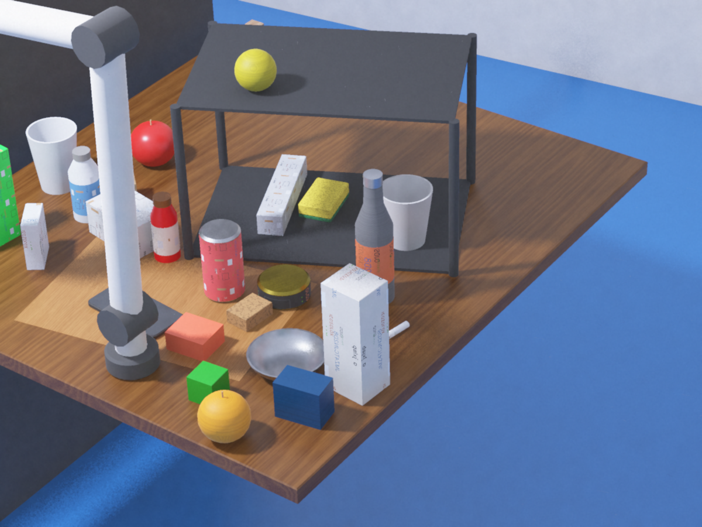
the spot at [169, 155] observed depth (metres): 3.35
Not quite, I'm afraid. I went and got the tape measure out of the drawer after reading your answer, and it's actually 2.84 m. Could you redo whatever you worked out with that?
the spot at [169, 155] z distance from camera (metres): 2.84
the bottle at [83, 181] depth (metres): 2.7
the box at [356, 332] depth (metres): 2.32
